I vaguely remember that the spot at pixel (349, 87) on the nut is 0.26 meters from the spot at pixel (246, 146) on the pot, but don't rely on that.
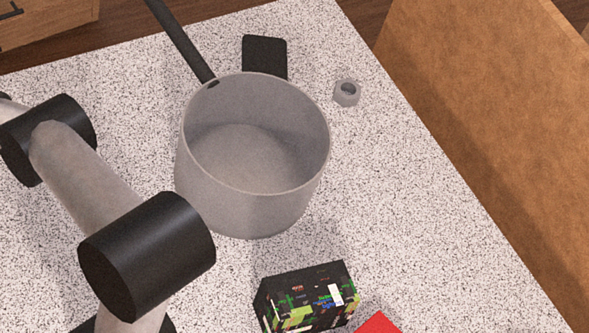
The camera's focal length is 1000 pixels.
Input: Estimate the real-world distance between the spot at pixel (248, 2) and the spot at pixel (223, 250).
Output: About 1.39 meters.
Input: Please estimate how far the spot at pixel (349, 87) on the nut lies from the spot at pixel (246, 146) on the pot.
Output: About 0.2 meters.
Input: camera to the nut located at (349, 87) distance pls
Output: About 1.52 meters.
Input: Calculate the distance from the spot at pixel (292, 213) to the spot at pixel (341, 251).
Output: About 0.1 meters.
